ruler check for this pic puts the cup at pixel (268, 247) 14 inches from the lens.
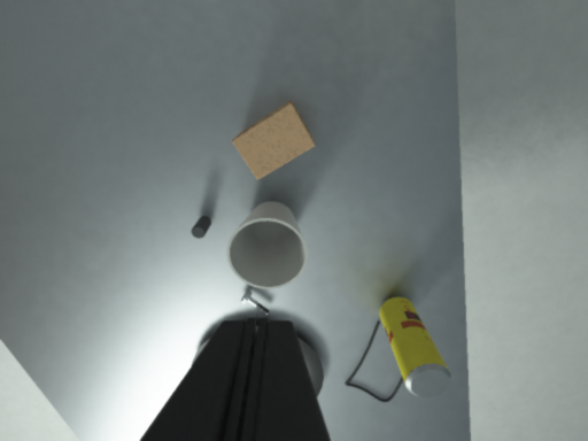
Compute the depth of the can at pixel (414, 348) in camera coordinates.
The z-distance from the camera to the can at pixel (414, 348) is 12.6 inches.
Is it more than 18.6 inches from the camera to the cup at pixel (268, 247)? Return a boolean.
False
